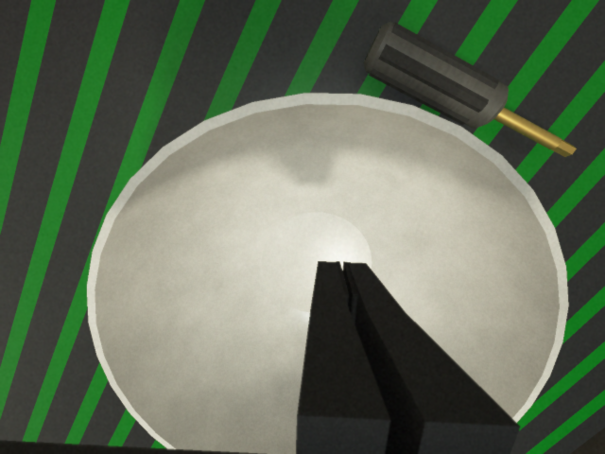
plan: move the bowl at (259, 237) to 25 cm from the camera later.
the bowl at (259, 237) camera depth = 17 cm
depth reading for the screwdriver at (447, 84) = 12 cm
